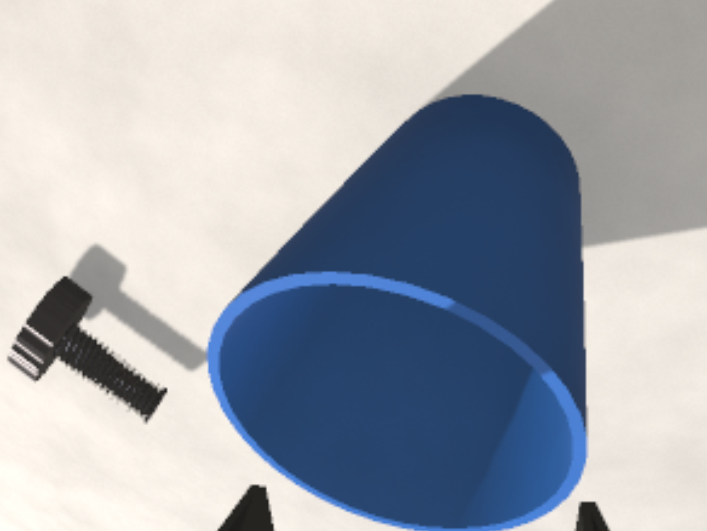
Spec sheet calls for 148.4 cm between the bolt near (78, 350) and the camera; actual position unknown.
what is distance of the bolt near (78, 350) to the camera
Approximately 33.6 cm.
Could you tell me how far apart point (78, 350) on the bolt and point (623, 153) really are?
Approximately 24.8 cm.
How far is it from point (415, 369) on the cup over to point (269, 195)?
Approximately 8.7 cm.
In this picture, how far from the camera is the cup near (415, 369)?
Approximately 22.6 cm.
